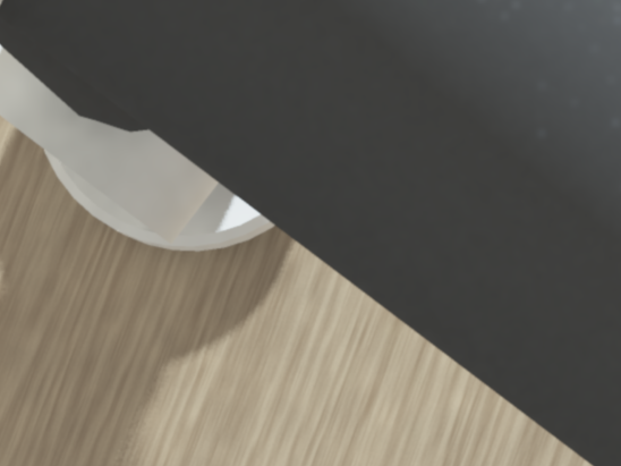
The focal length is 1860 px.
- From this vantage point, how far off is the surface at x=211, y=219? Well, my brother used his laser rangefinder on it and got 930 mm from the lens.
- 930 mm.
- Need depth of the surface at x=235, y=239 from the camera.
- 944 mm.
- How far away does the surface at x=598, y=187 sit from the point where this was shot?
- 383 mm.
